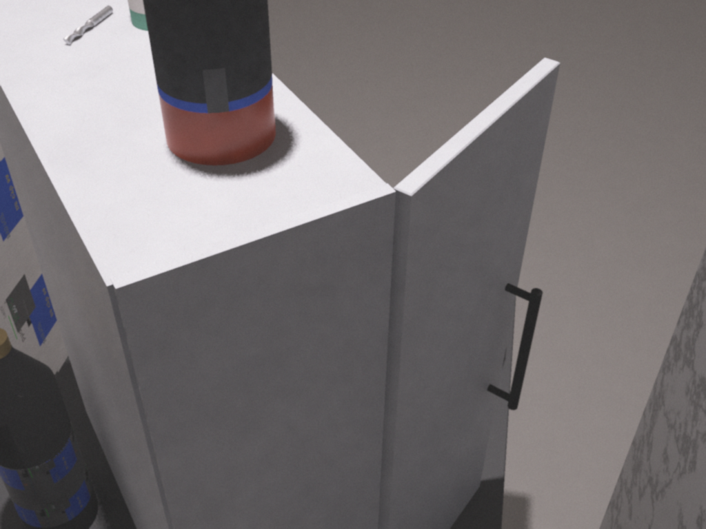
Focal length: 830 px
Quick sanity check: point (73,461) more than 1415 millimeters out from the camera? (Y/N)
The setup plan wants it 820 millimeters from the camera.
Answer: N
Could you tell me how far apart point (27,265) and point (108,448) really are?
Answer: ~462 millimeters
